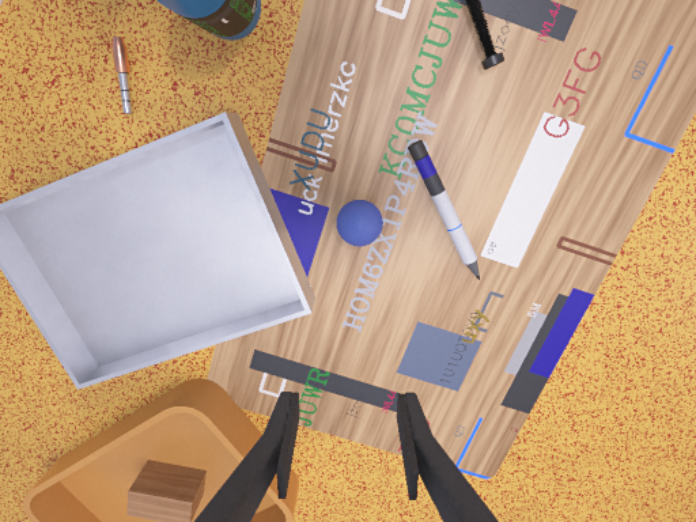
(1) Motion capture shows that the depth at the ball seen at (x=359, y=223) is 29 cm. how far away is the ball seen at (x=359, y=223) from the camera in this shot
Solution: That's 29 cm.
